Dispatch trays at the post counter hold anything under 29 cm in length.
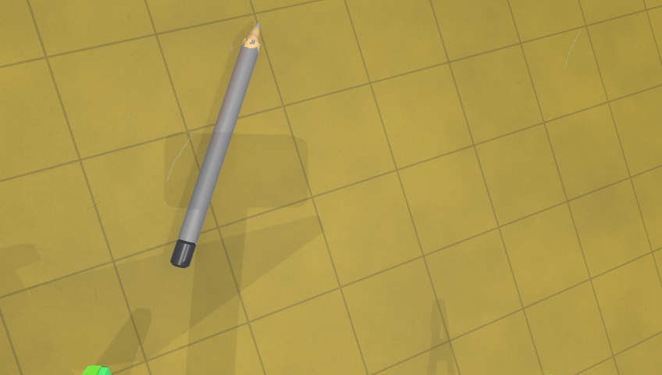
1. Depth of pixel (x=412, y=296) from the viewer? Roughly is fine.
~18 cm
